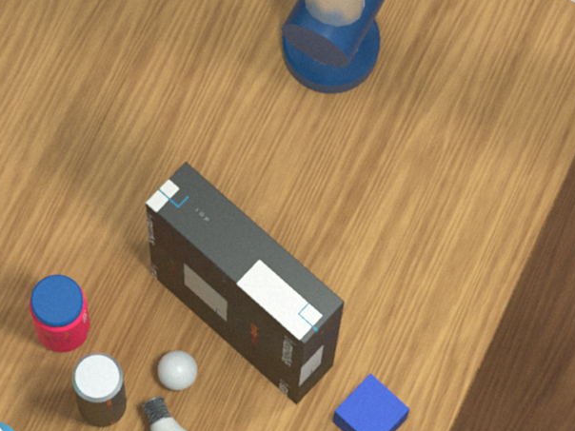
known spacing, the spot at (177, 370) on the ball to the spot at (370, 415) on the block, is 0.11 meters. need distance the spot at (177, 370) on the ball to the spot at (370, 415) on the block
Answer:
0.11 meters.
